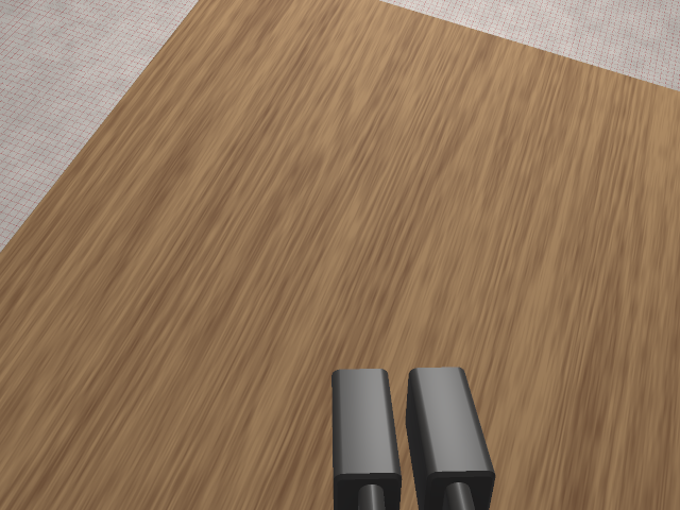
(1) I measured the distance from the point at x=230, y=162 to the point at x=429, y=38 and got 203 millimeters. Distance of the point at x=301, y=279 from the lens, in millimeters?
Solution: around 371 millimeters
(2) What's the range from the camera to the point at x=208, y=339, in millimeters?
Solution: around 349 millimeters
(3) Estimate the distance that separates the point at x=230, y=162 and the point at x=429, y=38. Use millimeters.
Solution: 203 millimeters
